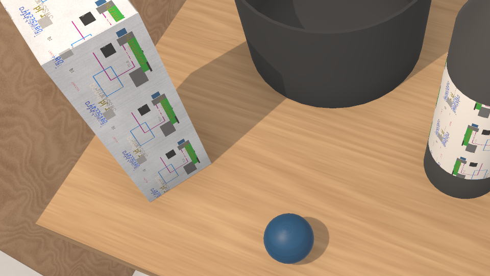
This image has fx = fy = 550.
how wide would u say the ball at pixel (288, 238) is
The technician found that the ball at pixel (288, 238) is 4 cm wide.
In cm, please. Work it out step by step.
Actual size ≈ 4.0 cm (as stated)
There's nothing to calculate: the width is 4.0 cm.
